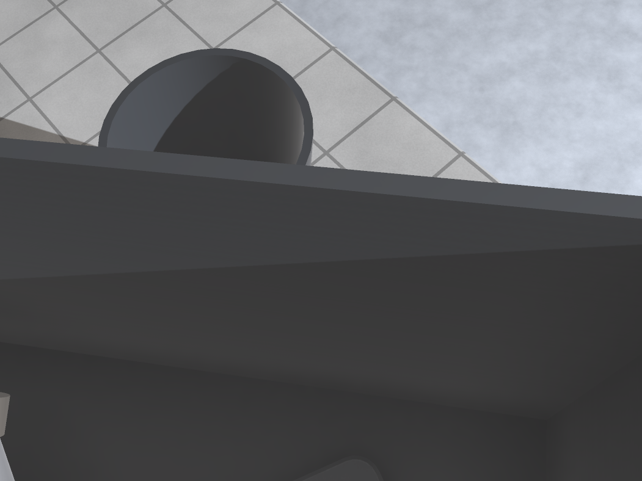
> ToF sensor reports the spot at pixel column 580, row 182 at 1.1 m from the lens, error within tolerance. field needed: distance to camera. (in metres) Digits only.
1.1
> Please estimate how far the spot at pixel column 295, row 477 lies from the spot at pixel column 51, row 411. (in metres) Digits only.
0.088
